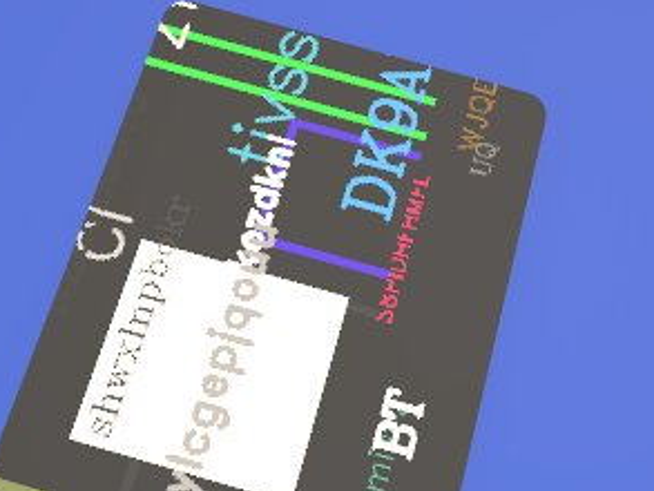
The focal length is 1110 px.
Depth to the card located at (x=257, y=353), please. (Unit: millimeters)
Looks like 136mm.

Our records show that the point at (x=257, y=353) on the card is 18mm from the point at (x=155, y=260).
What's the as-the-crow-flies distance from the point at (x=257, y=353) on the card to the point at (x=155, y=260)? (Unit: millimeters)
Based on your figure, 18mm.

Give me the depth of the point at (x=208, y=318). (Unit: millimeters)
The camera is 139mm from the point at (x=208, y=318).

